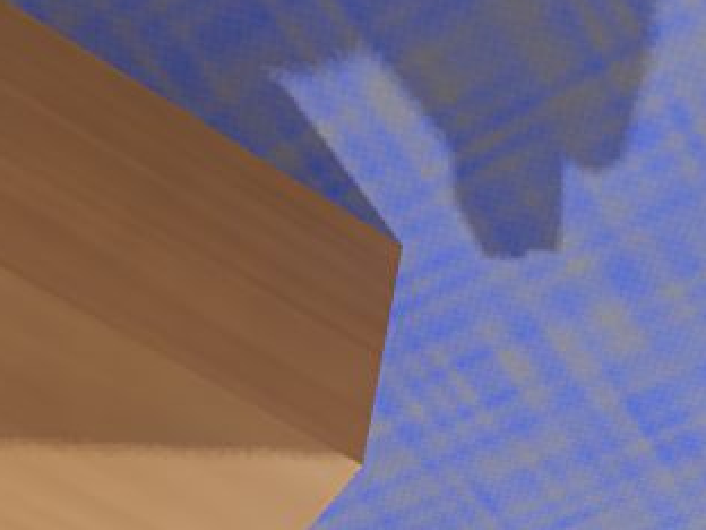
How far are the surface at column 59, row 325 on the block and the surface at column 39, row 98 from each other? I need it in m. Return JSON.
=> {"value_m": 0.04}
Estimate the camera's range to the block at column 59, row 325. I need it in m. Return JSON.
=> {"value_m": 0.138}
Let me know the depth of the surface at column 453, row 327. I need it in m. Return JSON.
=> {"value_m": 0.197}
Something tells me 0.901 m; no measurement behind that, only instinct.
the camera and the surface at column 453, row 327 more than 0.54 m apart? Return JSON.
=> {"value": false}
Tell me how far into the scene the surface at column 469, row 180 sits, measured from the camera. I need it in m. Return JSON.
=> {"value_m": 0.182}
